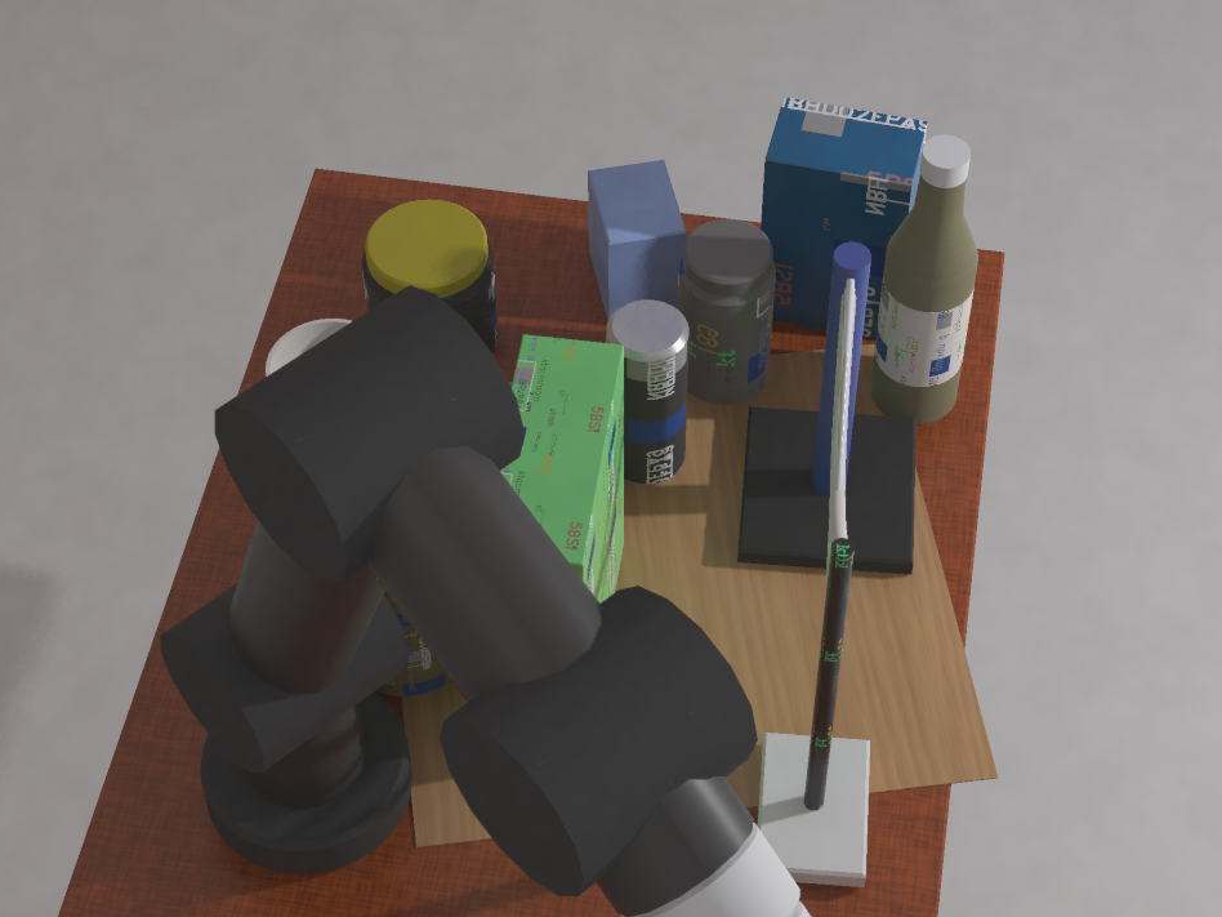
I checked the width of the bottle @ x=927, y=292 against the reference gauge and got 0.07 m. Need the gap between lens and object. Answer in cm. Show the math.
True span = 7.0 cm (given)
Opposite edges: (884, 272), (973, 285)
Span in pixels = sqrt((973 - 884)^2 + (285 - 272)^2) = 90 px
Focal length ≈ 2530 px
Distance = focal length * true span / span in pixels = 2530 * 7.0 / 90 = 196.8 cm
